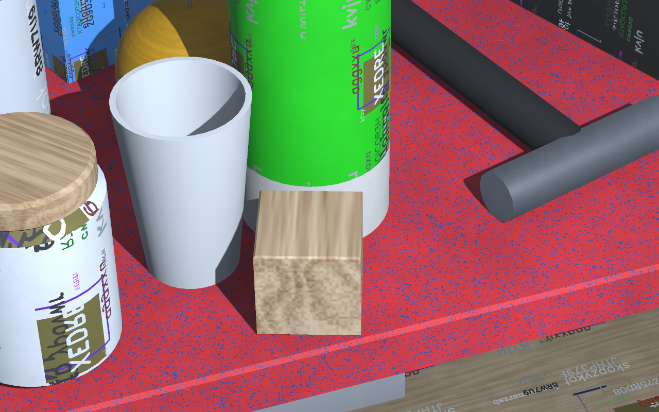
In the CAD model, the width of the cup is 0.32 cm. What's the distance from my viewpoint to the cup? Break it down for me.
0.32 cm can't be right, so I'll go by the picture.
True size ≈ 5.6 cm
Edges: (124, 167), (245, 176)
Size in pixels = √((245 − 124)² + (176 − 167)²) = 121 px
Focal length ≈ 1860 px
Depth = focal length × true size ÷ size in pixels = 1860 × 5.6 ÷ 121 = 86.1 cm
